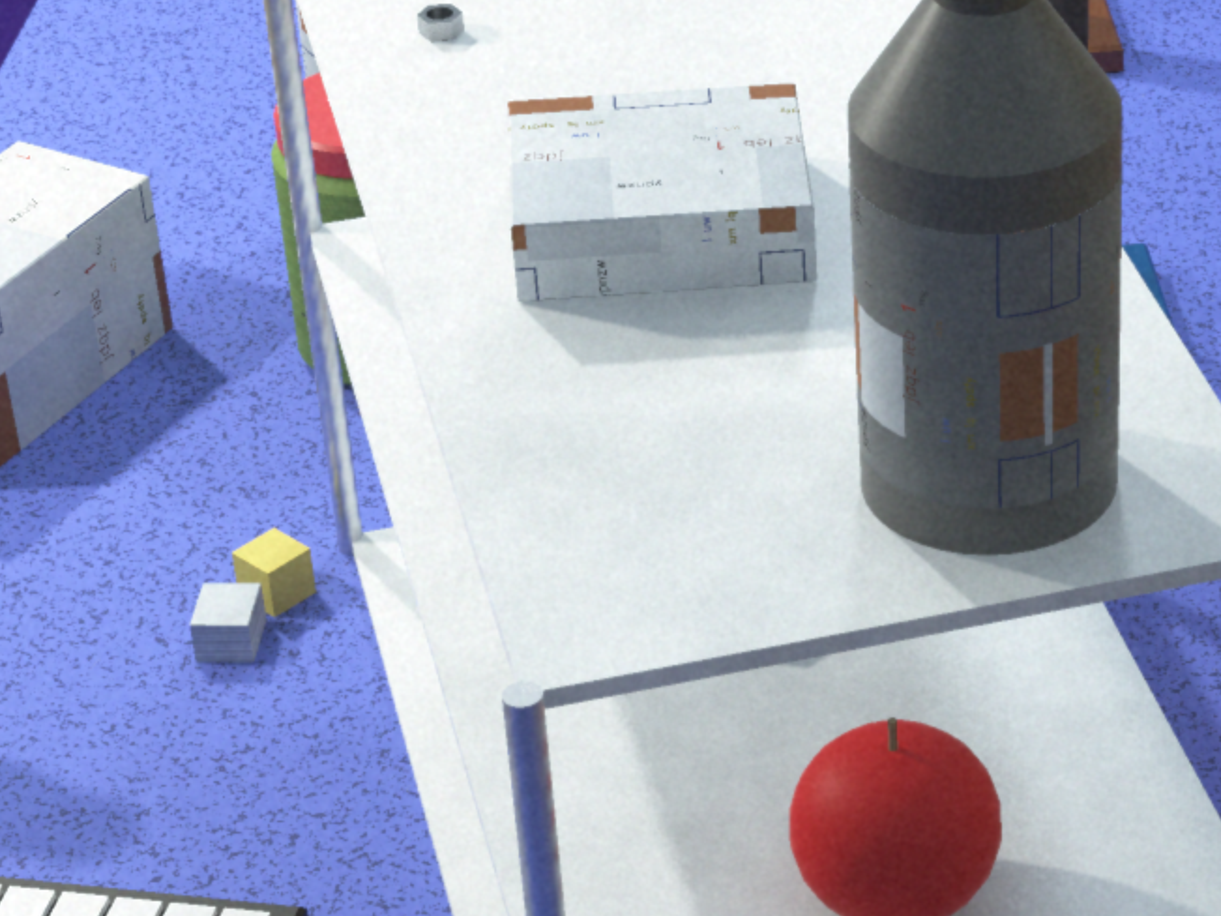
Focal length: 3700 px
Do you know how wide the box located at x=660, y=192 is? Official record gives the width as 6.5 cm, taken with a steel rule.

6.5 cm

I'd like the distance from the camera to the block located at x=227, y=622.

104.3 cm

